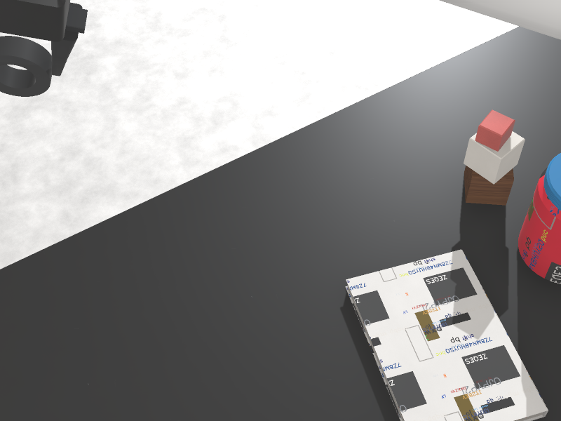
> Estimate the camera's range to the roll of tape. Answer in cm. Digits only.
62.7
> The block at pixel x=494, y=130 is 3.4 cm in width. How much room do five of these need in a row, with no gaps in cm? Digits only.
17
